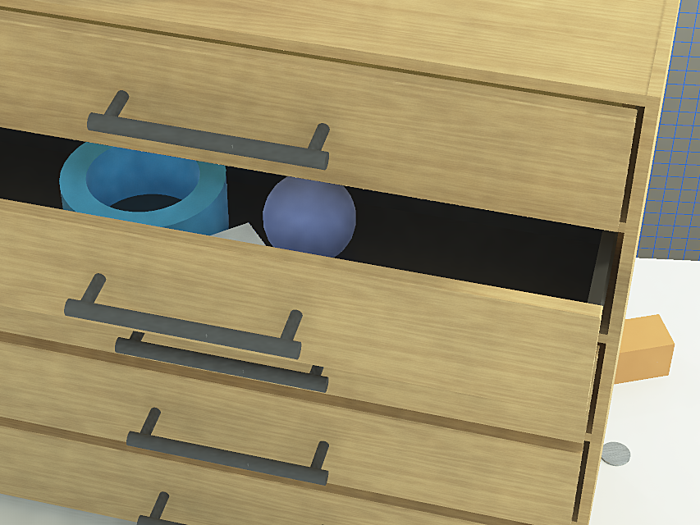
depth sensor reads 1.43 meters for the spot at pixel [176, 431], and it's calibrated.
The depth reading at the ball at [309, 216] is 1.25 meters.
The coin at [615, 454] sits 1.61 meters from the camera.
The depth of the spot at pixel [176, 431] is 1.43 meters.
